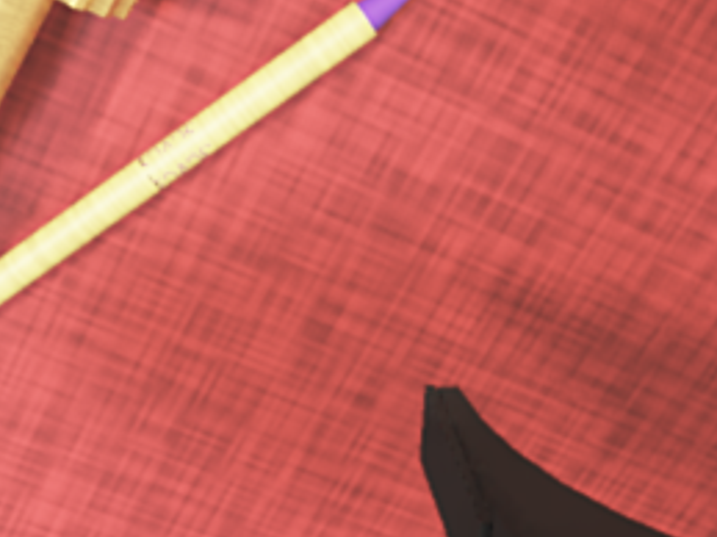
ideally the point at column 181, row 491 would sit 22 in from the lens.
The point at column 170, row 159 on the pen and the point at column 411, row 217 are 2.4 in apart.
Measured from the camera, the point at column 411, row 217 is 12.1 in away.
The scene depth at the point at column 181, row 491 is 13 in.
